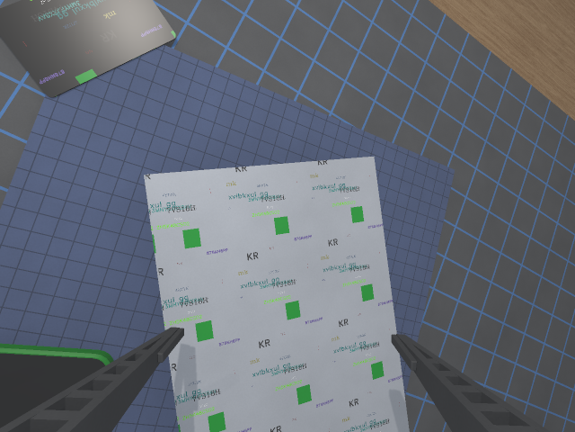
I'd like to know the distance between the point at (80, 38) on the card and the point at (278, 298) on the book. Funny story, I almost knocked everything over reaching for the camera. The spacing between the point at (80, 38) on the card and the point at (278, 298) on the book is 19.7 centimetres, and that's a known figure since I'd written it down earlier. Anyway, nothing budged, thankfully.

19.7 centimetres

